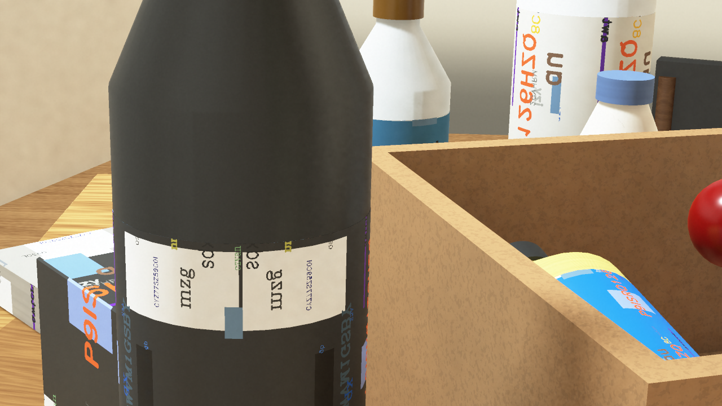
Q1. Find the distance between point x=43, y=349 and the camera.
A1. It's 0.484 meters away.

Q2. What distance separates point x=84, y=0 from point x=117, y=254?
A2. They're about 4.124 meters apart.

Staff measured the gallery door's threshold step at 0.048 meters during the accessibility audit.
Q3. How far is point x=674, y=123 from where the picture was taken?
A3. Somewhere near 2.003 meters.

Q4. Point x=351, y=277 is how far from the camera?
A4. Roughly 0.347 meters.

